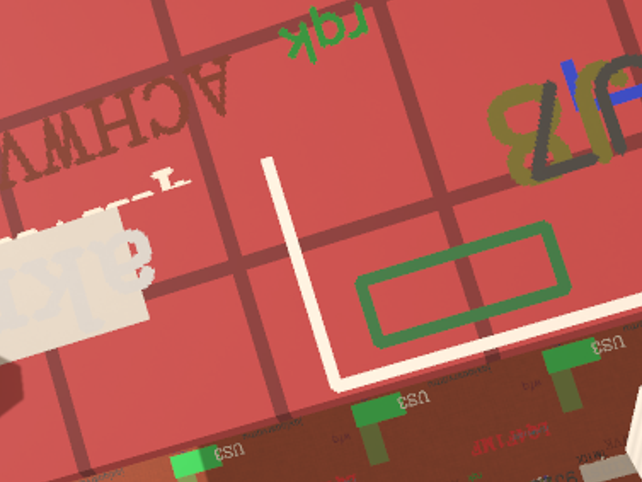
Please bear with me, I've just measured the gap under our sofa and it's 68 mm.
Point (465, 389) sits 952 mm from the camera.
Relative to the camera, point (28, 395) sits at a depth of 174 mm.
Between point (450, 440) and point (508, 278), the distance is 832 mm.
